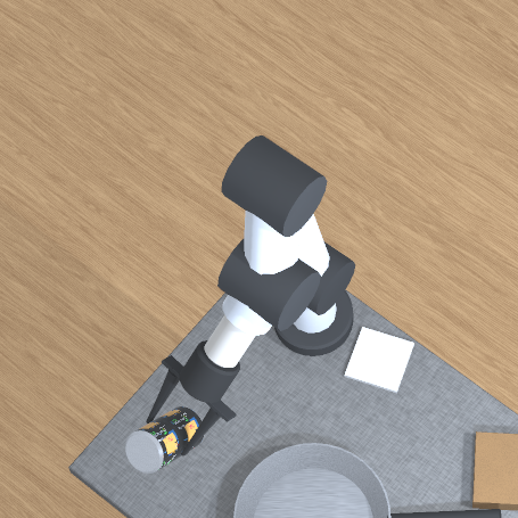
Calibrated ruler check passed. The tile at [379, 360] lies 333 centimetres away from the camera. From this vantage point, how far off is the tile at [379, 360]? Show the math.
Depth ≈ 333.0 cm (given)
No estimate is needed, so the answer is 333.0 cm.
